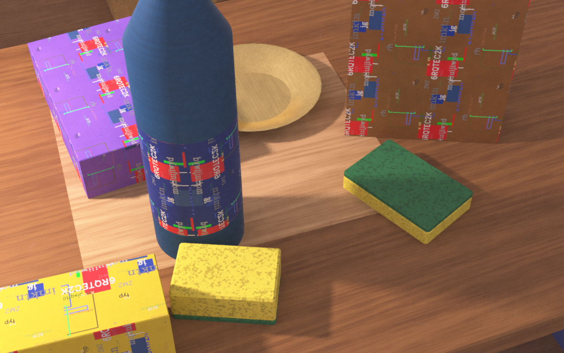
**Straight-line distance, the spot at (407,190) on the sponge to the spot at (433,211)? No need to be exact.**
Approximately 4 centimetres.

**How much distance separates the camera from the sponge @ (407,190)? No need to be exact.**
About 84 centimetres from the camera.

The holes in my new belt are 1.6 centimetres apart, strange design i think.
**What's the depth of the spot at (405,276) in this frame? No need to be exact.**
About 79 centimetres.

